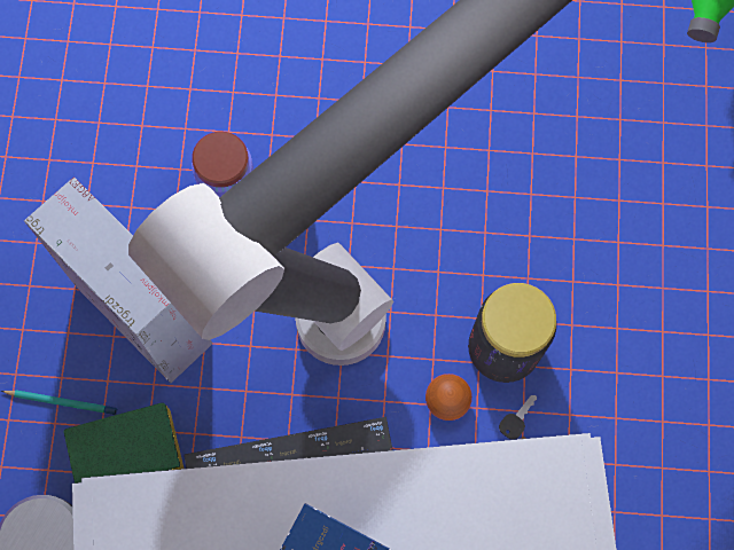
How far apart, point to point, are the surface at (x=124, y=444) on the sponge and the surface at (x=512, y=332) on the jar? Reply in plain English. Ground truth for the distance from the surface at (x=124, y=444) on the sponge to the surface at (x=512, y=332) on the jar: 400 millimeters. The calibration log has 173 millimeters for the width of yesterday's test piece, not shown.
I get 400 millimeters.
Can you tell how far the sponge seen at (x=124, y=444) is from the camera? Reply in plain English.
That's 1219 millimeters.
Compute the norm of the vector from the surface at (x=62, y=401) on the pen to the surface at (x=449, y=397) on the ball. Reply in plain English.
It comes to 398 millimeters.
